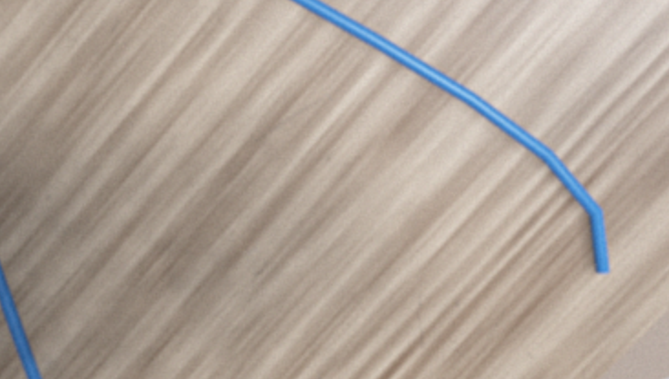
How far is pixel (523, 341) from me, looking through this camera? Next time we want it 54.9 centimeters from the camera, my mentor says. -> 27.6 centimeters.
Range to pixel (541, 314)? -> 27.4 centimeters.
